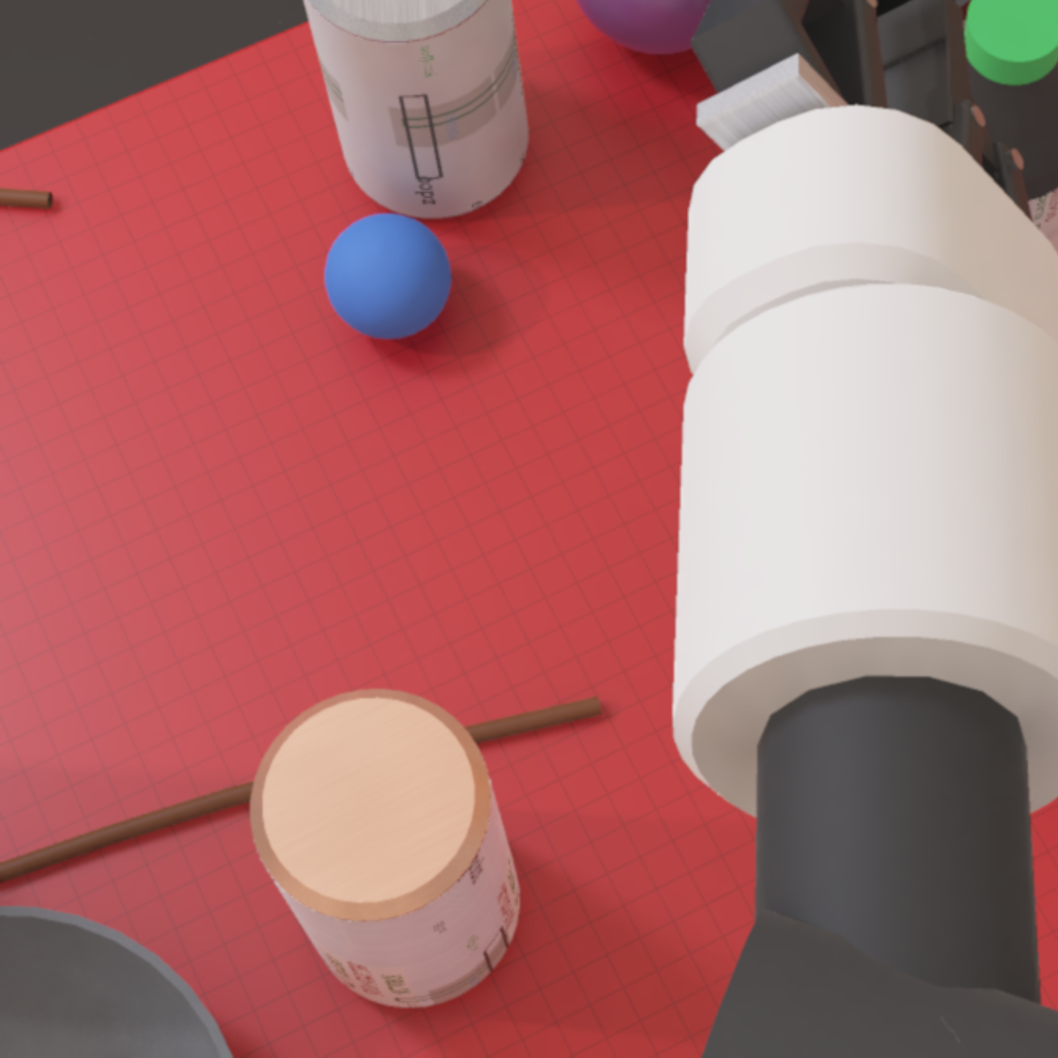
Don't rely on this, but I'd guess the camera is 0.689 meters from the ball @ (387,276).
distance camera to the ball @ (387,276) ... 0.864 meters
